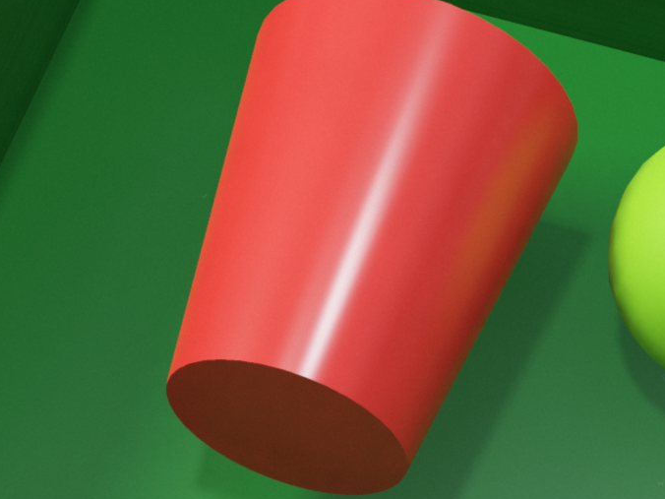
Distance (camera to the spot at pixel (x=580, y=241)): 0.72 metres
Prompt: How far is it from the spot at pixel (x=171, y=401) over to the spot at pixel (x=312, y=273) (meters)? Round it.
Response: 0.06 metres

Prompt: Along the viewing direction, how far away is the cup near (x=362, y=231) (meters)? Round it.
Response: 0.63 metres

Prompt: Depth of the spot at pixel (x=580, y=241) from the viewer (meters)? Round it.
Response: 0.72 metres

